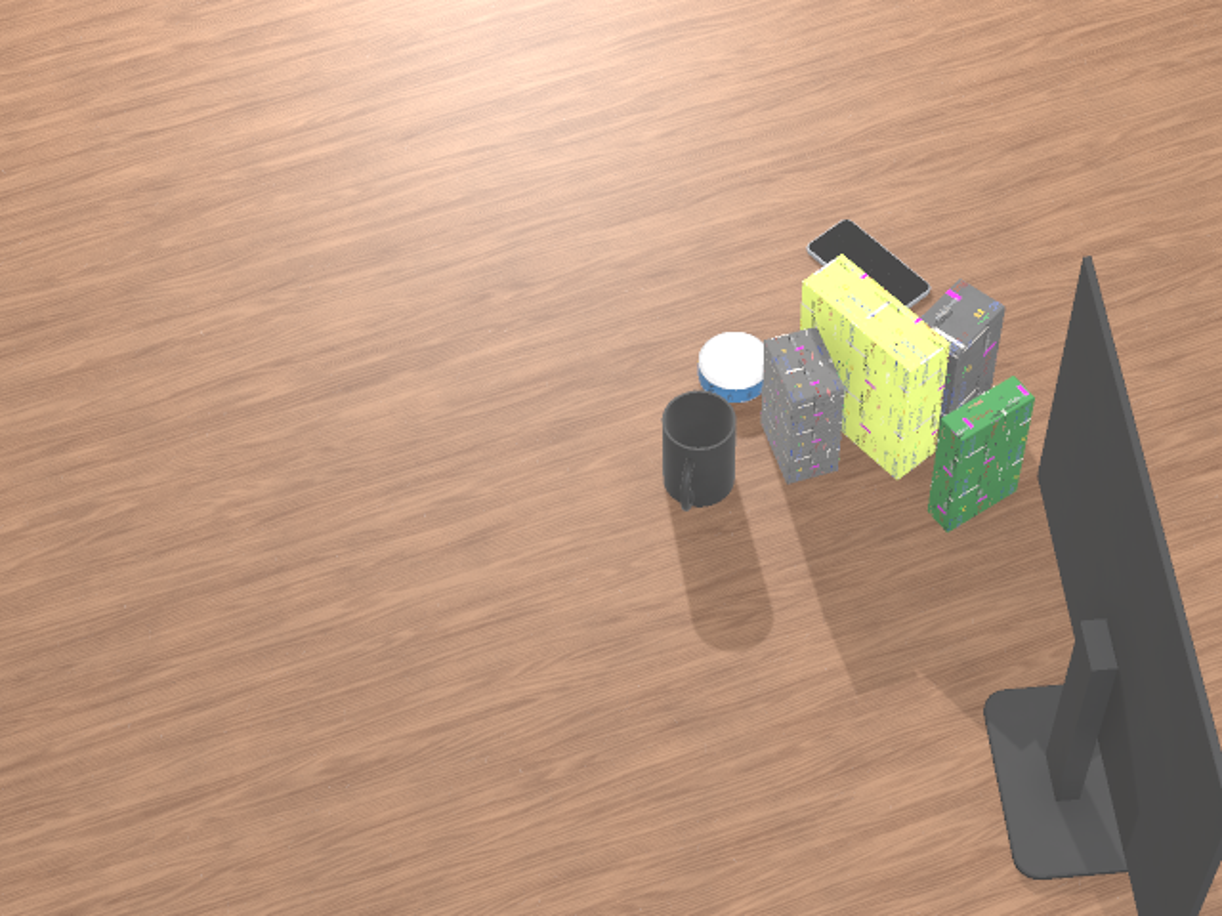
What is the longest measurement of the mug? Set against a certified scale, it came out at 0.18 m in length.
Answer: 0.18 m
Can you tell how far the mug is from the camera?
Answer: 3.71 m
